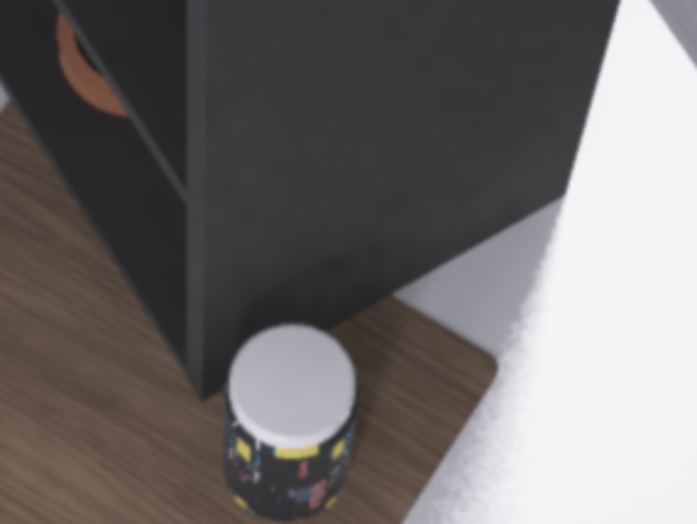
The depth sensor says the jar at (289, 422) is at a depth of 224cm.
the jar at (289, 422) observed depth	224cm
